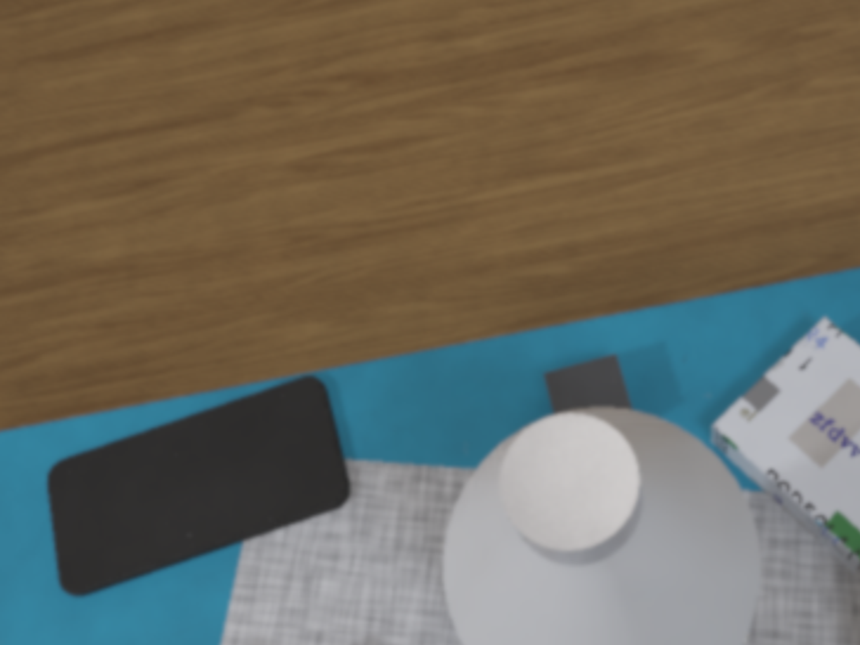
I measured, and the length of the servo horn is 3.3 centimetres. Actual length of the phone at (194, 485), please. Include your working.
Depth ~ 58.1 cm
Edges: (53, 534), (336, 437)
Apparent size = sqrt((336 - 53)**2 + (534 - 437)**2) = 299 px
Focal length ~ 1130 px
True size = depth * apparent size / focal length = 58.1 * 299 / 1130 = 15.4 cm
